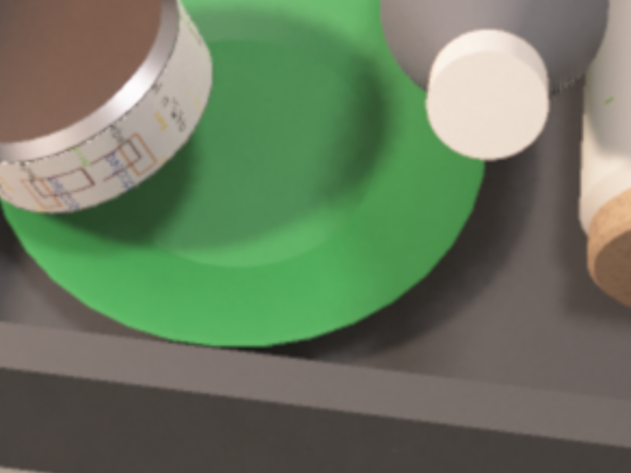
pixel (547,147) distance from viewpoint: 574 millimeters
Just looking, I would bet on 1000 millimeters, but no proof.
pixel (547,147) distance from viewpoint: 574 millimeters
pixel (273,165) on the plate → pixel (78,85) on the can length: 93 millimeters
